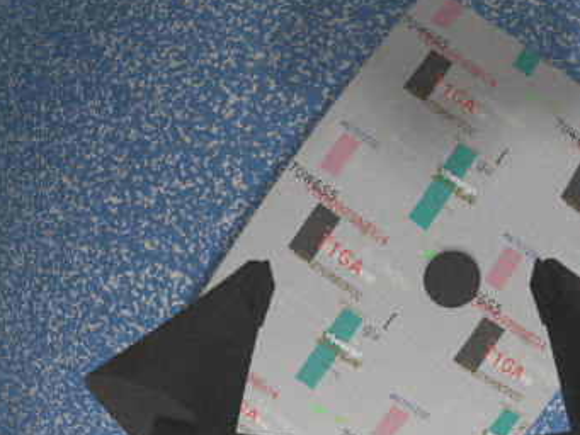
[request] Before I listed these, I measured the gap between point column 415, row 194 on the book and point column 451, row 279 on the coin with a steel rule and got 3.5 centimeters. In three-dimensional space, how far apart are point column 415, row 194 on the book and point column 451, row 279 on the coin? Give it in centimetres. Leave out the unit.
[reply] 3.5
